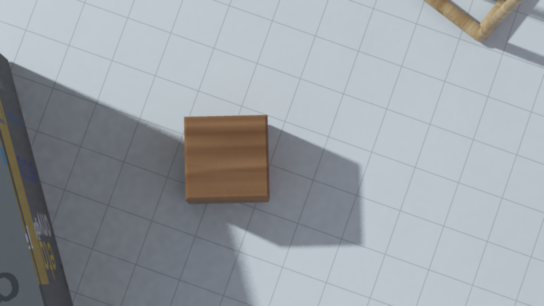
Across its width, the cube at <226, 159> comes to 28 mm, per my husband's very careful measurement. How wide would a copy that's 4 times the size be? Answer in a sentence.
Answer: That would be 112 mm.
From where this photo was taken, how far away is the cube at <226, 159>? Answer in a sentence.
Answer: The distance from the camera to the cube at <226, 159> is 473 mm.
